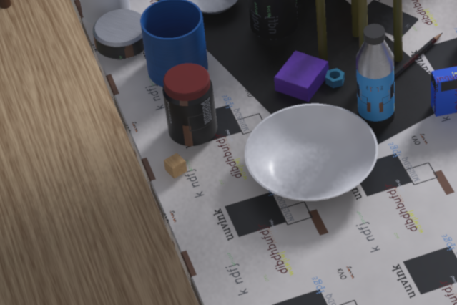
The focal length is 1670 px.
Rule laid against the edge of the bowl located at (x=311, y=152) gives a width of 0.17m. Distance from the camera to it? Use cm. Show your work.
Real span = 17.0 cm (given)
Edges: (244, 152), (377, 152)
Apparent span = 377 - 244 = 133 px
Depth = focal length * real span / apparent span = 1670 * 17.0 / 133 = 213.5 cm
